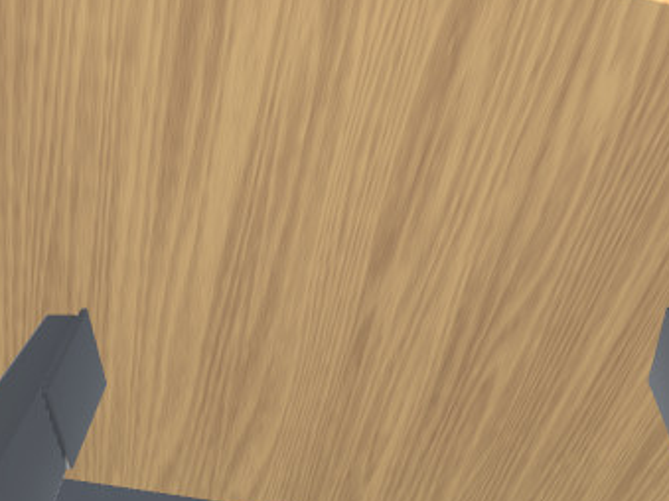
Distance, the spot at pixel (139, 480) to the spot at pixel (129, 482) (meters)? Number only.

0.004

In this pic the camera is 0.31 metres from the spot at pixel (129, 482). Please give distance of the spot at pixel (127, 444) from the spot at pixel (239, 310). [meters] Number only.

0.078

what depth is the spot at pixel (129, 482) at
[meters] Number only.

0.31

